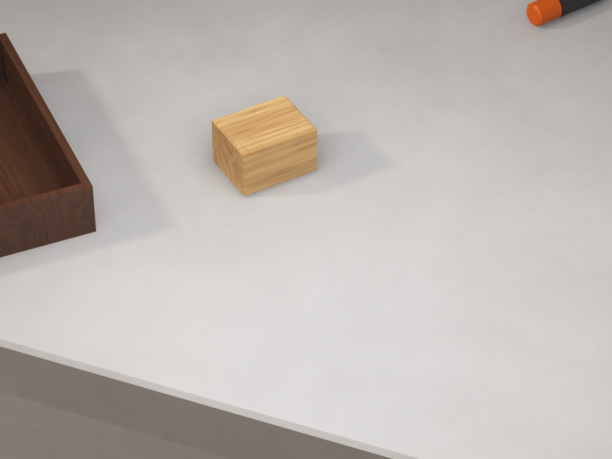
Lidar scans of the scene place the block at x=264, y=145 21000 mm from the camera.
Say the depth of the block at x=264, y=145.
About 1033 mm, going by the photo. Is 21000 mm a typo?
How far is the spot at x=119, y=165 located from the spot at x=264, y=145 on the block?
70 mm.
